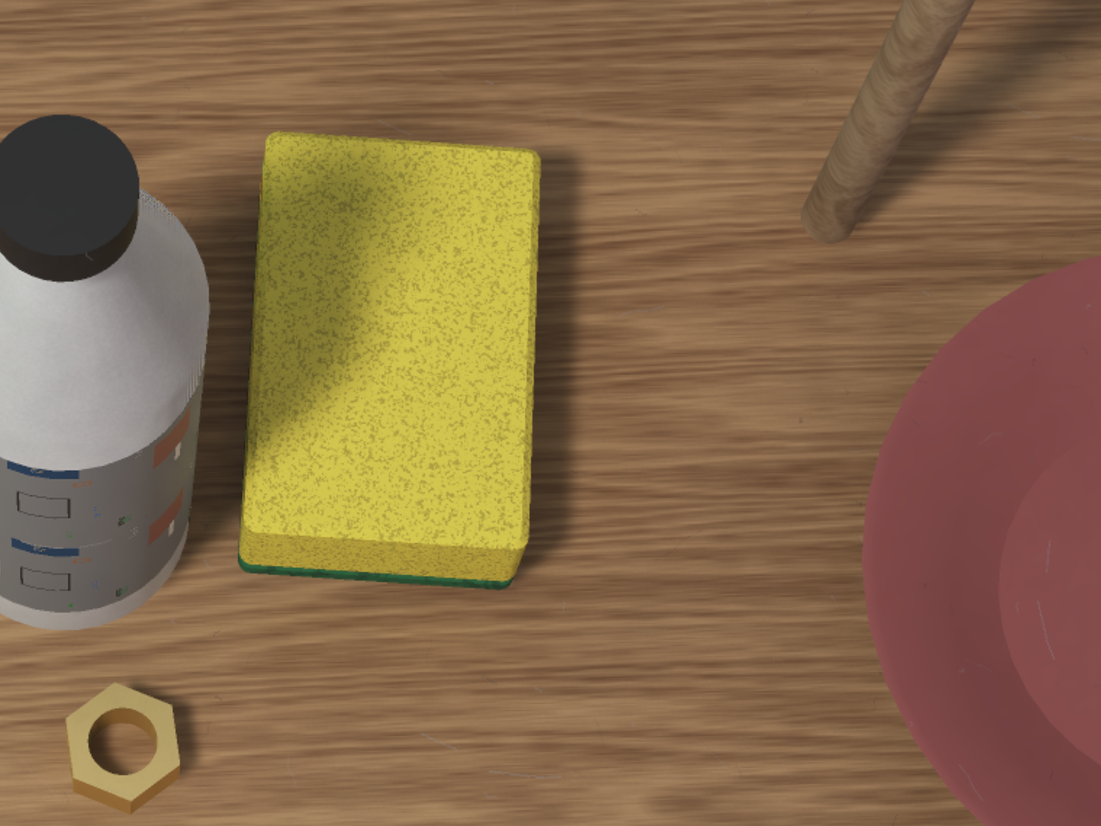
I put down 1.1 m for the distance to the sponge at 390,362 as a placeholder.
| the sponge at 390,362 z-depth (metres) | 0.835 |
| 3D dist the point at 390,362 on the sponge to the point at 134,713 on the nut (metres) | 0.105 |
